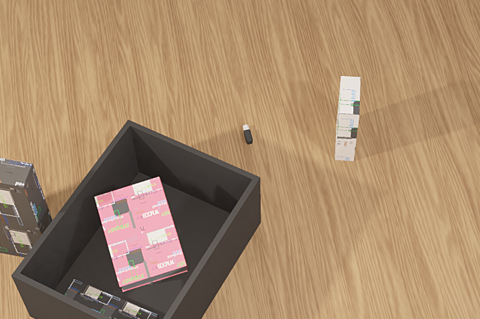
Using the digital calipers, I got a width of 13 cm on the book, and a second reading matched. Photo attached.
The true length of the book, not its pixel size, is 19 cm.
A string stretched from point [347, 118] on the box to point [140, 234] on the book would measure 49 cm.
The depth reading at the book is 191 cm.
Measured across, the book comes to 13 cm.
